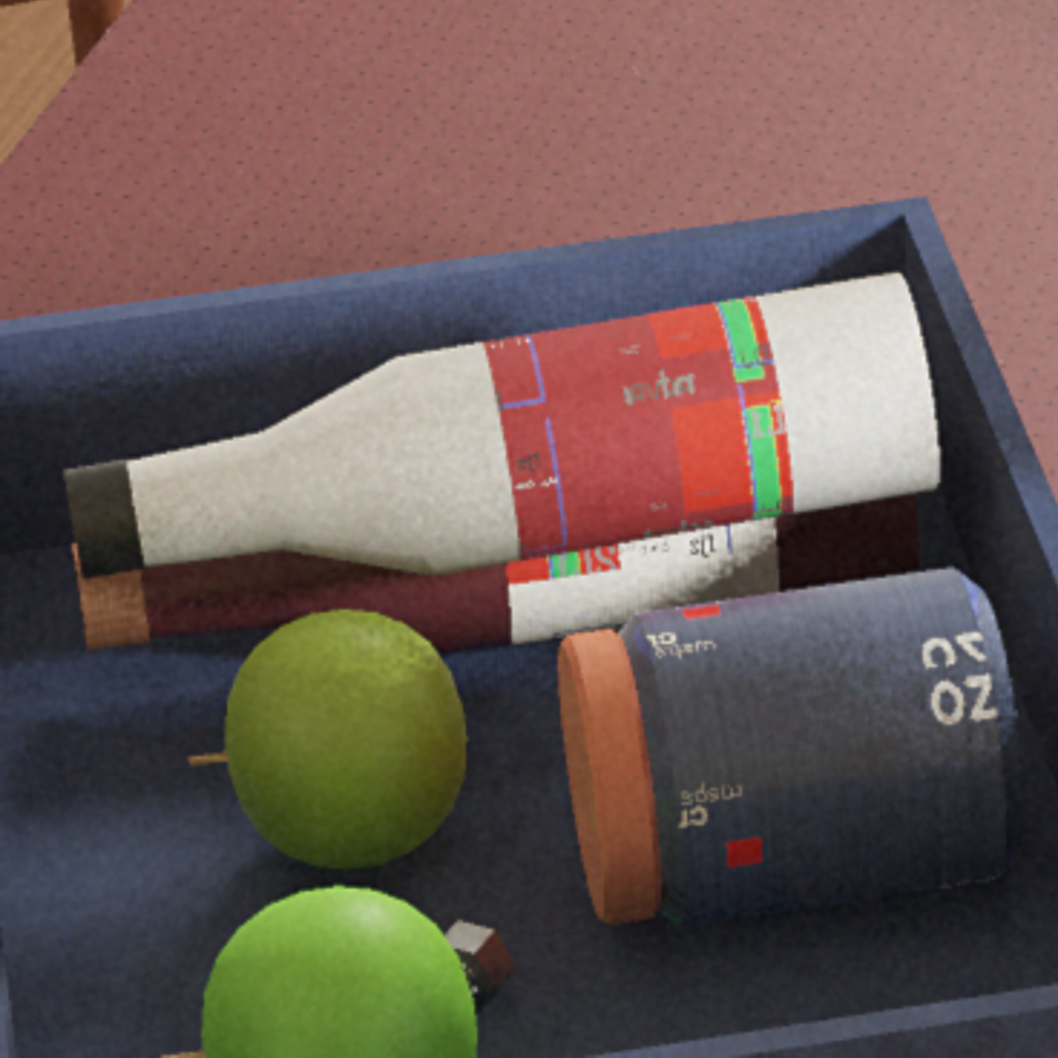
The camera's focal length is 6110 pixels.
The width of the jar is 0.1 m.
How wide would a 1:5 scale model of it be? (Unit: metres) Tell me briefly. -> It works out to 0.02 m.
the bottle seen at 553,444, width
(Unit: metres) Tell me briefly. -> 0.07 m wide.
